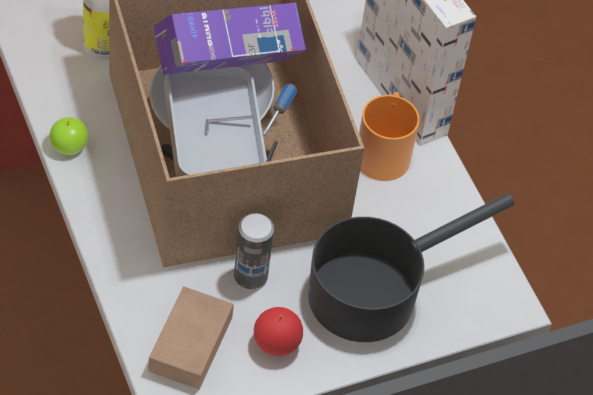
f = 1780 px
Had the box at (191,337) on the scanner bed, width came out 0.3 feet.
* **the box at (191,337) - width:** 0.3 feet
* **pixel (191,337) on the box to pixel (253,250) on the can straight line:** 0.6 feet
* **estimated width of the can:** 0.2 feet
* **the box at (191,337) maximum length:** 0.5 feet
